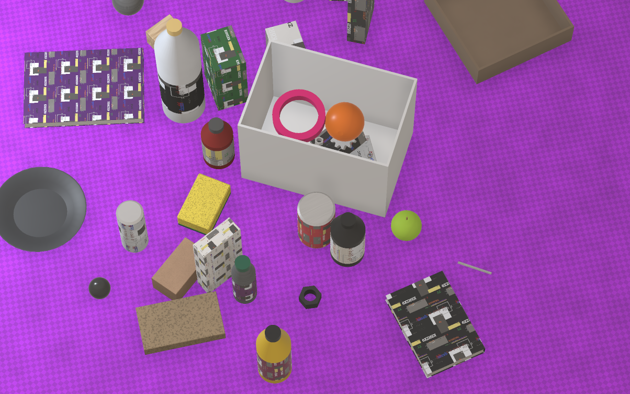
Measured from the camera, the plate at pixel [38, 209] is 13 ft away.
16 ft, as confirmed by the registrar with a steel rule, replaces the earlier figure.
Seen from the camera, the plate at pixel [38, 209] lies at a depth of 16 ft.
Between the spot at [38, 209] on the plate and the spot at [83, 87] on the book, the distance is 1 ft.
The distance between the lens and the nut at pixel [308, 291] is 16 ft.
